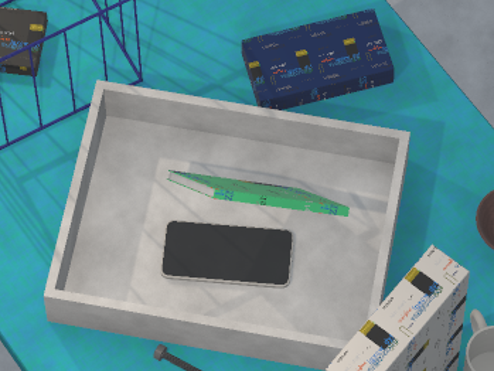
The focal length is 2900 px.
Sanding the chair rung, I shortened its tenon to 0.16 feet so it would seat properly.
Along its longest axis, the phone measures 0.5 feet.
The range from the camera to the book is 11.5 feet.
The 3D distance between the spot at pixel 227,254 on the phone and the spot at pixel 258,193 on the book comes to 0.5 feet.
